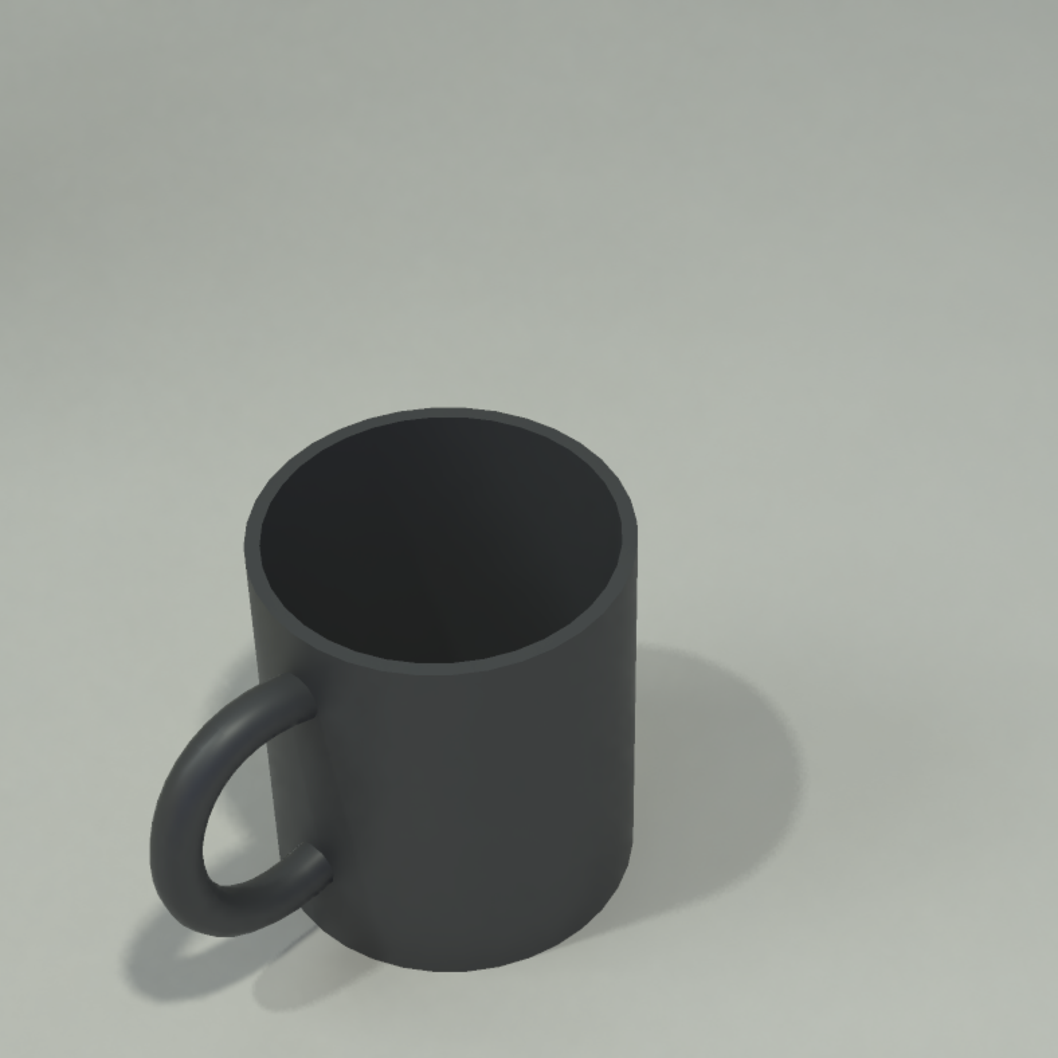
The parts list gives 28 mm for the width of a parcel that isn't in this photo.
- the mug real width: 75 mm
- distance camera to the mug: 512 mm
